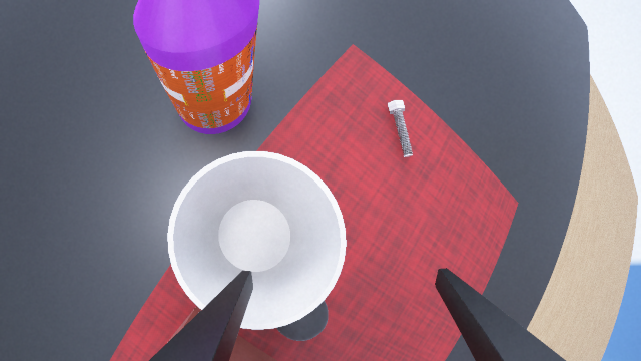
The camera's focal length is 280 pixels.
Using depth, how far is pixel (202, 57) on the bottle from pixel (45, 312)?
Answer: approximately 281 mm
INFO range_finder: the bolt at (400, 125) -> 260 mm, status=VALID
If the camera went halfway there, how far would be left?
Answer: 130 mm
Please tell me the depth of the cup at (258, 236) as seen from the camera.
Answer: approximately 217 mm
